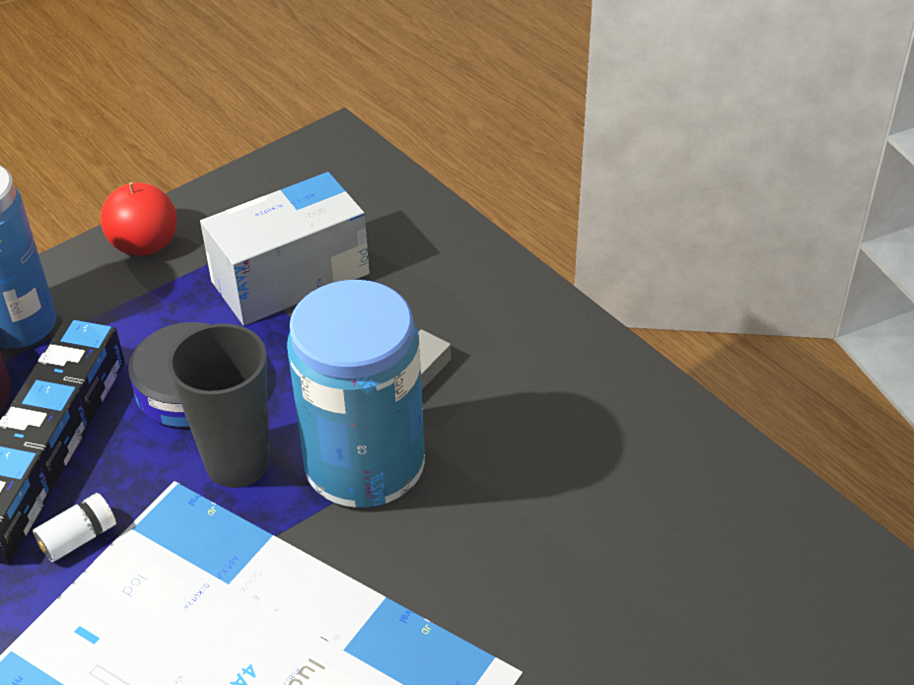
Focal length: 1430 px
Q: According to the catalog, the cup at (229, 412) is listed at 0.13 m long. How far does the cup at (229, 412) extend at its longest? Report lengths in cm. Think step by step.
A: True size = 13.0 cm (from the question)
No estimate is needed, so the answer is 13.0 cm.
